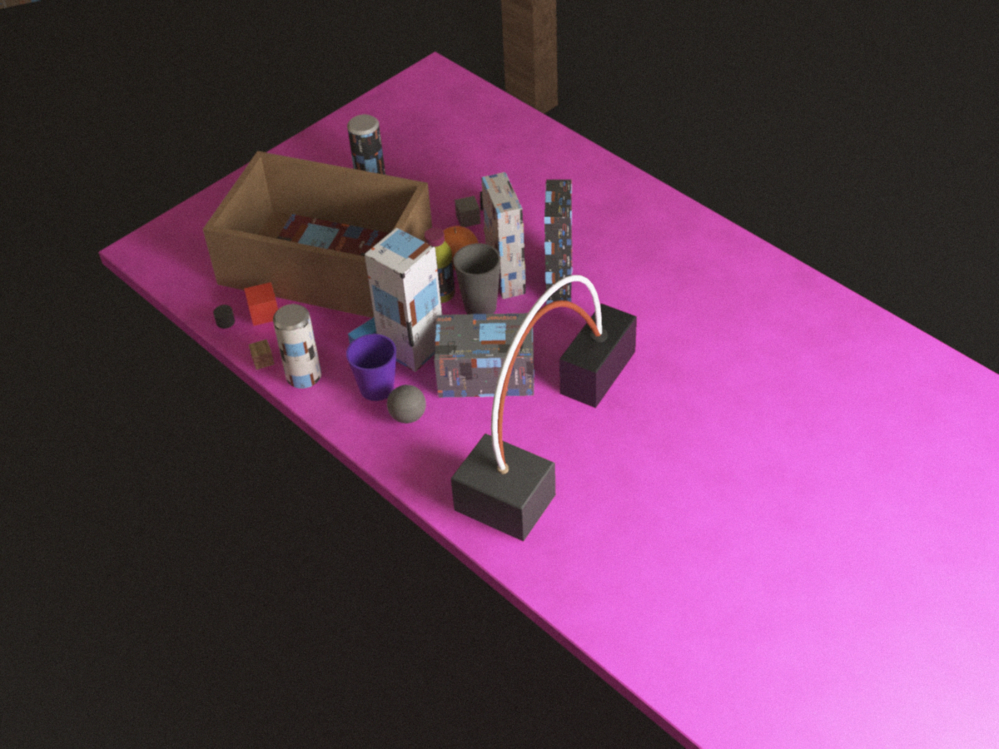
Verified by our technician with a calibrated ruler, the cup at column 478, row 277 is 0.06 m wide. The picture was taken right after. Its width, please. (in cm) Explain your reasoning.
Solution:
True size = 6.0 cm (your figure)
So the width is 6.0 cm.
